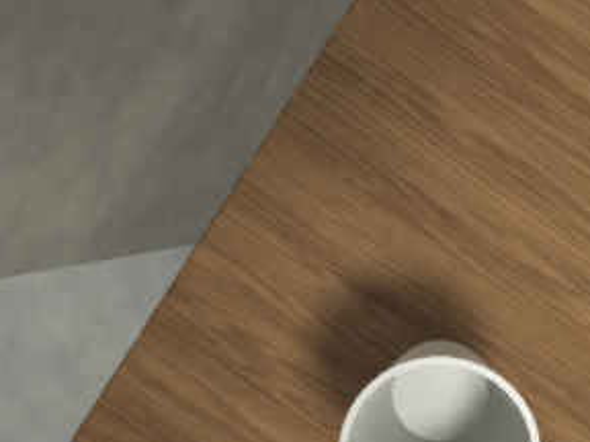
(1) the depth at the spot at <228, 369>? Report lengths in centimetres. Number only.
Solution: 46
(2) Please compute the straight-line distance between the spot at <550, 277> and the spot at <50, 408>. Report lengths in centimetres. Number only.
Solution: 101.5
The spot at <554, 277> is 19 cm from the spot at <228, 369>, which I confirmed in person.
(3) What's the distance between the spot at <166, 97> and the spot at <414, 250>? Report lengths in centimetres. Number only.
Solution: 39.9
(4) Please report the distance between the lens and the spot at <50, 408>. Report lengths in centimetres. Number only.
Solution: 131.7
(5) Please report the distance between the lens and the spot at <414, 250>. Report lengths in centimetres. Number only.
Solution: 45.4
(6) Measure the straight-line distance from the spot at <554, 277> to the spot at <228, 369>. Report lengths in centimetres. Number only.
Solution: 19
